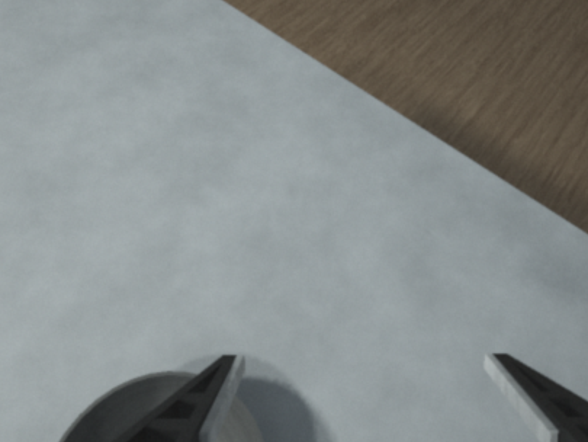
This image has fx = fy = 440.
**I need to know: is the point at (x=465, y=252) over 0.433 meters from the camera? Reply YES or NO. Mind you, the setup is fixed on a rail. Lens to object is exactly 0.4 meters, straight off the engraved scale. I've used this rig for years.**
NO

